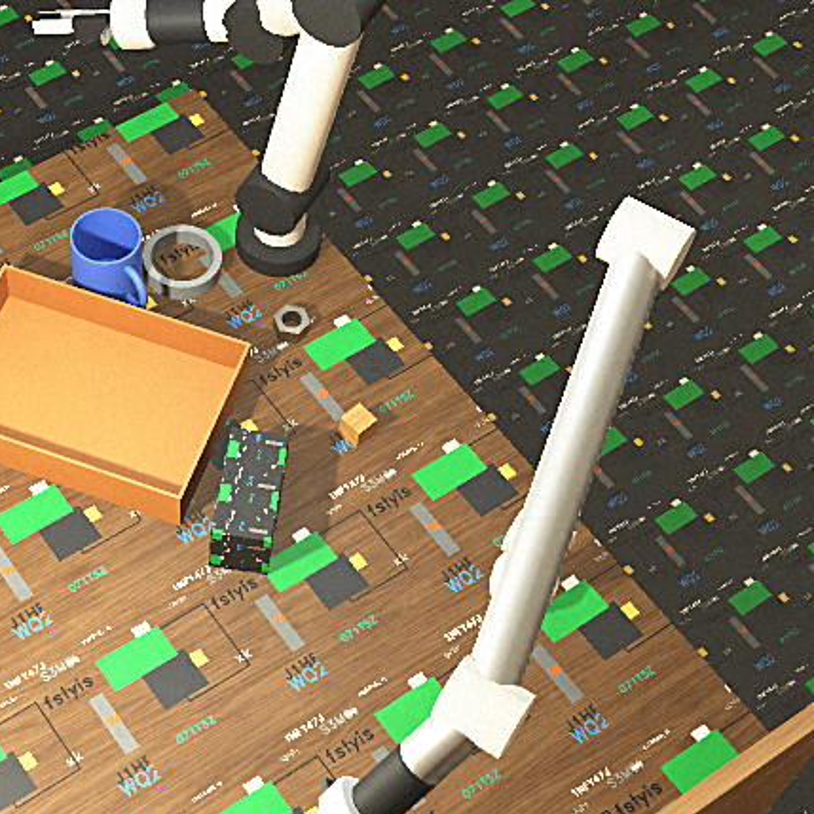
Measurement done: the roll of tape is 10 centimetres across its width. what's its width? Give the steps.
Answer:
Real span = 10.0 cm (from the question)
So the width is 10.0 cm.
